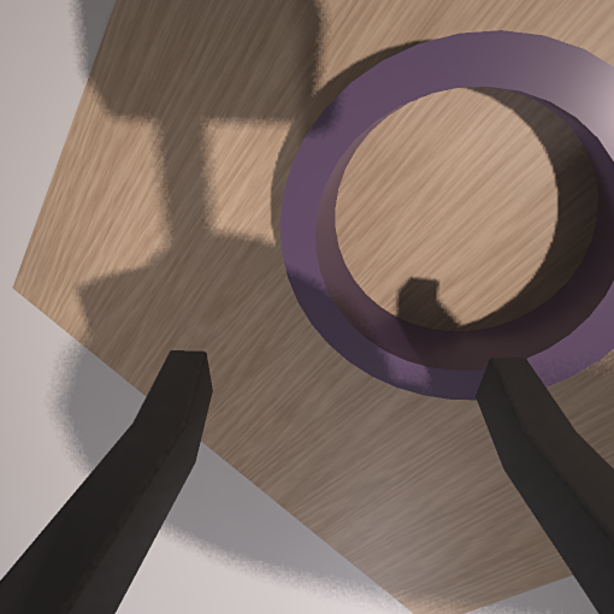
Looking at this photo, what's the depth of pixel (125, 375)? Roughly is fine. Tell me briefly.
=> Pixel (125, 375) has a depth from the camera of 21 centimeters.
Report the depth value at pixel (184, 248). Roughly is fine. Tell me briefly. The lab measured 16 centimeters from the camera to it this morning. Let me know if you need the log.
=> Pixel (184, 248) has a depth from the camera of 16 centimeters.
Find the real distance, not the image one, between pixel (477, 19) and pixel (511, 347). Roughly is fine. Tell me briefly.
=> A string stretched from pixel (477, 19) to pixel (511, 347) would measure 9 centimeters.
